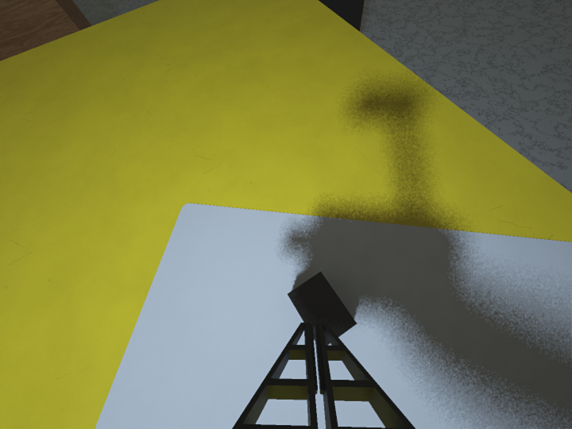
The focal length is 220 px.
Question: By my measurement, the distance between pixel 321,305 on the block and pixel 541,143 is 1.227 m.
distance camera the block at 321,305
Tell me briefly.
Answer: That's 0.147 m.

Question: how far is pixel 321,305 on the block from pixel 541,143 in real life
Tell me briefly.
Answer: Straight line: 1.227 m.

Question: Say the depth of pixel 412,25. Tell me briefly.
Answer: The depth is 1.254 m.

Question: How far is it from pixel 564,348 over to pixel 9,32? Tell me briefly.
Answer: I get 1.748 m.

